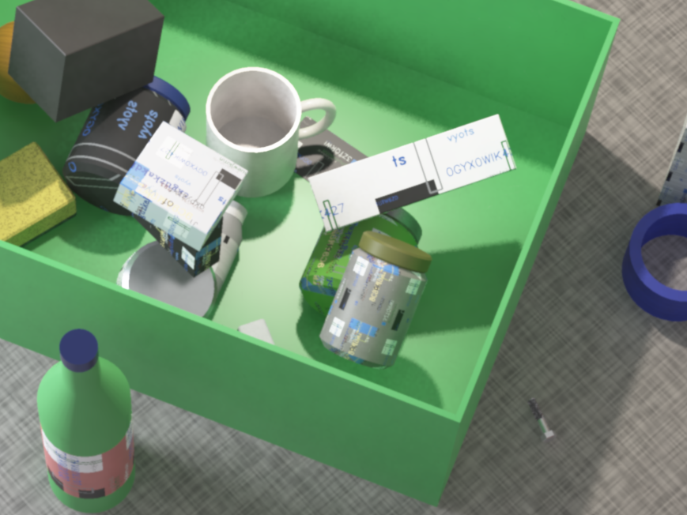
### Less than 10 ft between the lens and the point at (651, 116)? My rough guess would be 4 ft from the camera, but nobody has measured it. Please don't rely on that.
Yes.

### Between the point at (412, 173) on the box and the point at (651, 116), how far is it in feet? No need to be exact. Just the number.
1

